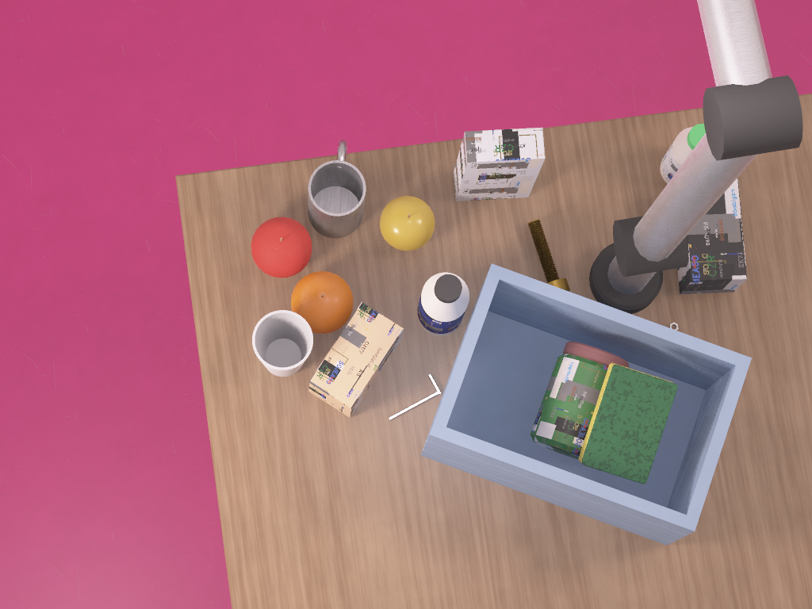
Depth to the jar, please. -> 2.24 meters
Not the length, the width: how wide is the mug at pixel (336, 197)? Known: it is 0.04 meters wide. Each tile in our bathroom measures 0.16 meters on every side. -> 0.04 meters
